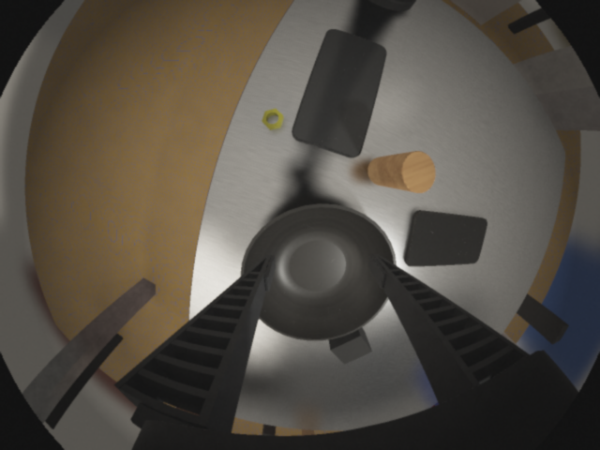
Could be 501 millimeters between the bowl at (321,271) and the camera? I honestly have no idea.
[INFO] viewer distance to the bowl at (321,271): 227 millimeters.
